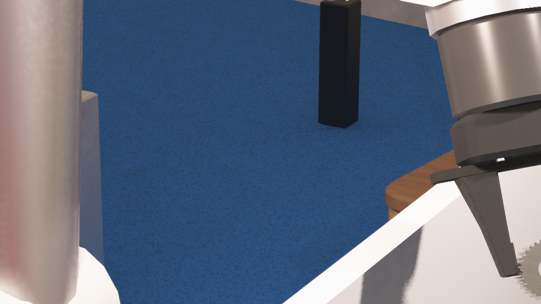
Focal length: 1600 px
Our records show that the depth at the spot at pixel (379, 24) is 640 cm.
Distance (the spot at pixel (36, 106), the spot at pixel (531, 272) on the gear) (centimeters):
51.2
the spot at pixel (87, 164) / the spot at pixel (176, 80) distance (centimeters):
198.1
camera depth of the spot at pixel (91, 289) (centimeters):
160.3
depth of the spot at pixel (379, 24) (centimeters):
640
